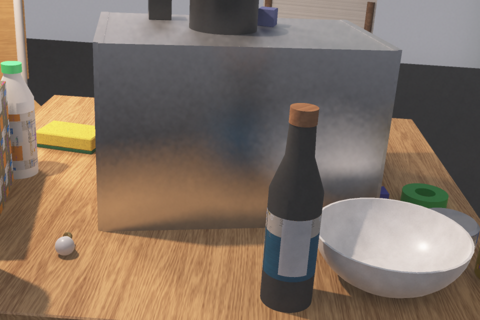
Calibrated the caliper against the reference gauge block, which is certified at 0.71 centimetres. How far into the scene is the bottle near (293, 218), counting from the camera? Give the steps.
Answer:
Physical size ≈ 5.8 cm
Edge pixels: (267, 205), (322, 210)
Size in the image = √((322 - 267)² + (210 - 205)²) = 55 px
Focal length ≈ 630 px
Distance from the camera = focal length × physical size / size in the image = 630 × 5.8 / 55 = 66.4 cm
